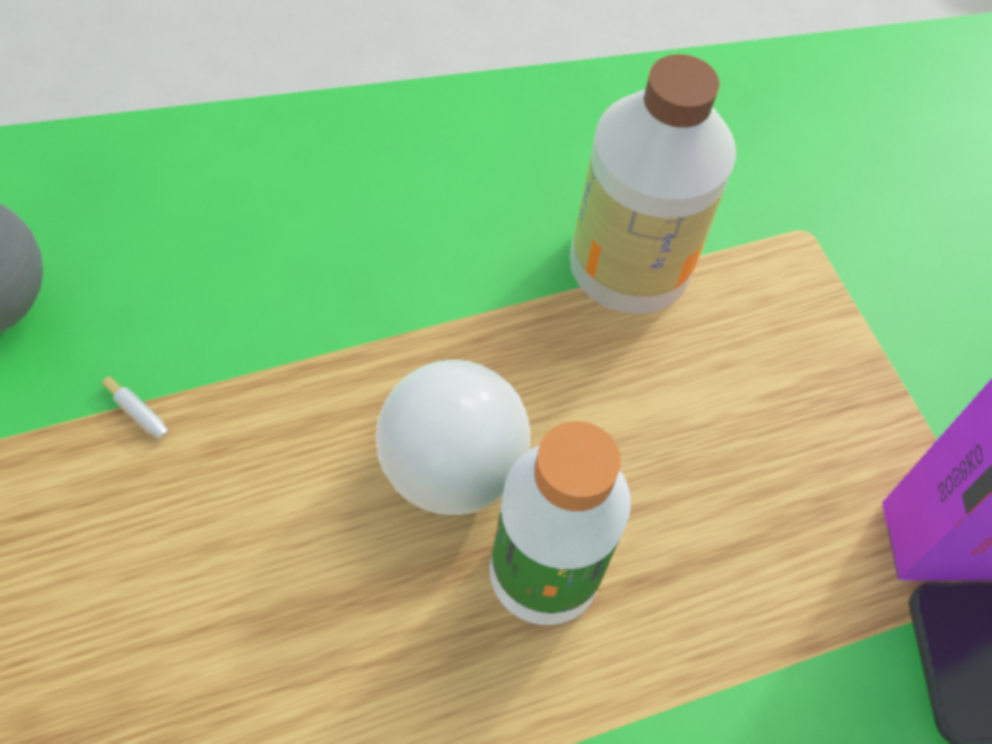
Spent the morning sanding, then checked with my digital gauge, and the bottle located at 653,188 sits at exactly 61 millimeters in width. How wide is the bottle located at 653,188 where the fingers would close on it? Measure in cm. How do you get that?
Physical size ≈ 6.1 cm (from the question)
There's nothing to calculate: the width is 6.1 cm.
